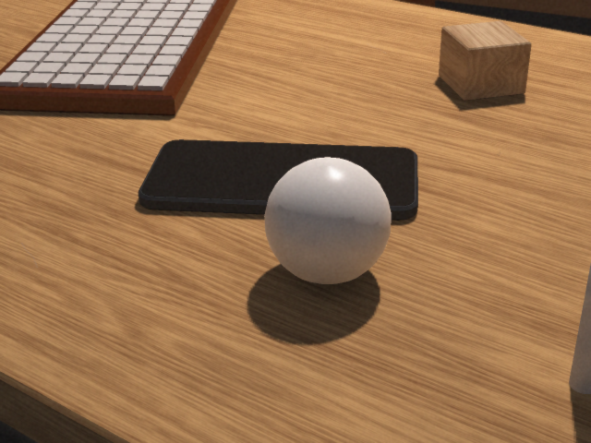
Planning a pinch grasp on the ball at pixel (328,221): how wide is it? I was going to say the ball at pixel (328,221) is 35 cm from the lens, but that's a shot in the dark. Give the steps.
Distance from the camera ≈ 39.1 cm
Edge pixels: (283, 176), (372, 265)
Span in pixels = sqrt((372 - 283)^2 + (265 - 176)^2) = 126 px
Focal length ≈ 900 px
True span = distance from the camera * span in pixels / focal length = 39.1 * 126 / 900 = 5.5 cm
